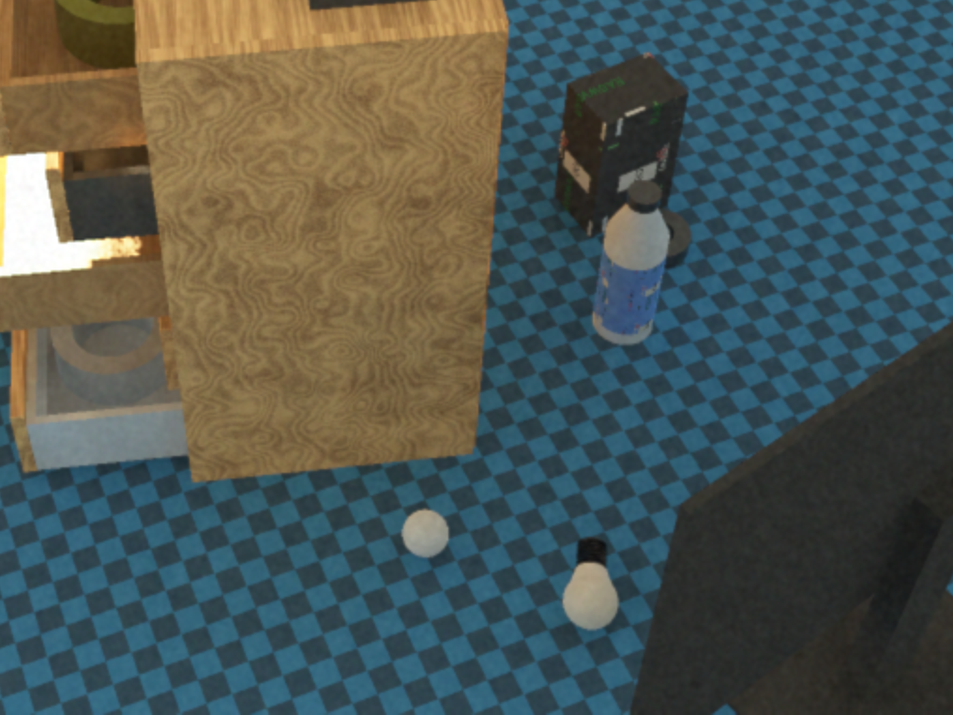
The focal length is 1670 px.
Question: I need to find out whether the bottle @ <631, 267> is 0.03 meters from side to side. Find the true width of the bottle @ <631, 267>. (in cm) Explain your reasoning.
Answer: Distance from the camera ~ 153.4 cm
Edge pixels: (602, 256), (663, 267)
Size in pixels = sqrt((663 - 602)**2 + (267 - 256)**2) = 62 px
Real size = distance from the camera * size in pixels / focal length = 153.4 * 62 / 1670 = 5.7 cm
